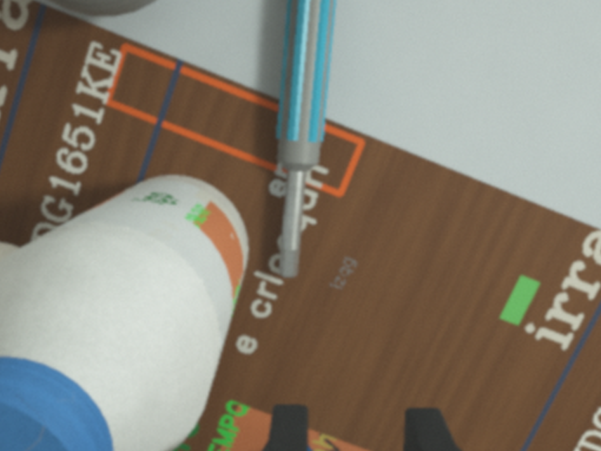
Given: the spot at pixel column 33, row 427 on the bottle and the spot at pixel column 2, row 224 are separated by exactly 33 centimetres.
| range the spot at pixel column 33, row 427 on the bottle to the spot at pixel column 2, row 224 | 33 centimetres |
